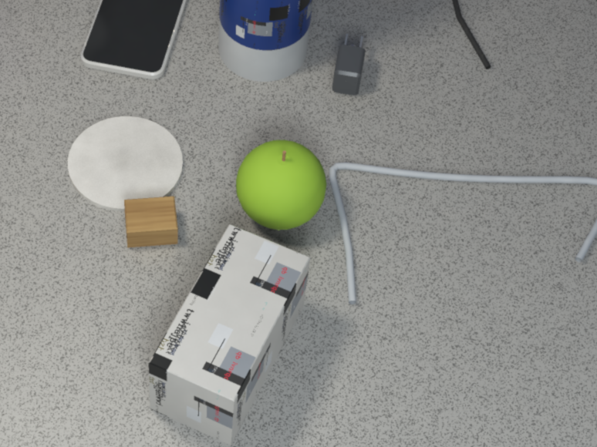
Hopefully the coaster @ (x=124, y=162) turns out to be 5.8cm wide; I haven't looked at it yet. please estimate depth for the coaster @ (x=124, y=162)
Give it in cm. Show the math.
Real span ~ 9.1 cm
Endpoints: (70, 181), (177, 143)
Span in pixels = sqrt((177 - 70)**2 + (181 - 143)**2) = 114 px
Focal length ~ 1400 px
Depth = focal length * real span / span in pixels = 1400 * 9.1 / 114 = 111.8 cm
